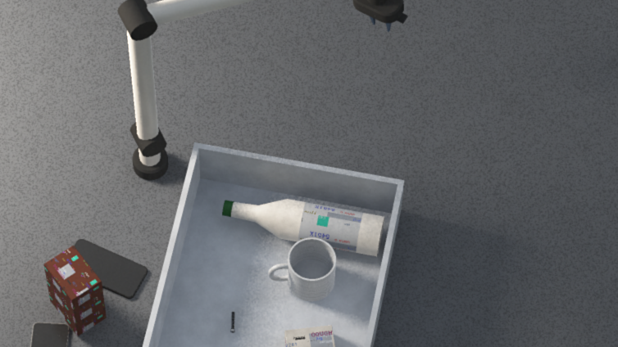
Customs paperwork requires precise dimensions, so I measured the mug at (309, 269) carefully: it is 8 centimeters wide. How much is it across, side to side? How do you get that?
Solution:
Real size: about 8.0 cm (your figure)
Answer: 8.0 cm
